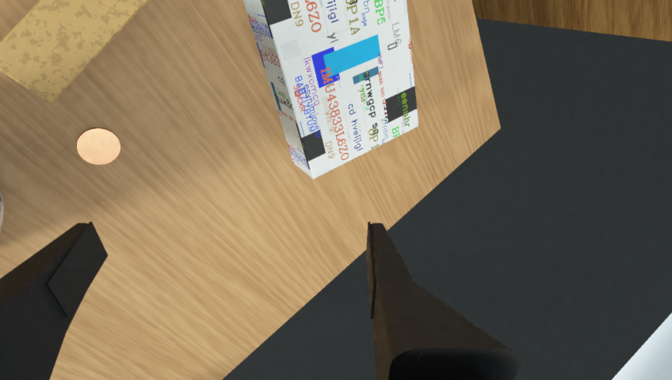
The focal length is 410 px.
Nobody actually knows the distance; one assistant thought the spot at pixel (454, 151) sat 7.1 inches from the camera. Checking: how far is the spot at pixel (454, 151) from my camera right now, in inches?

about 14.6 inches

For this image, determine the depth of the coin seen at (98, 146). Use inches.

about 8.6 inches

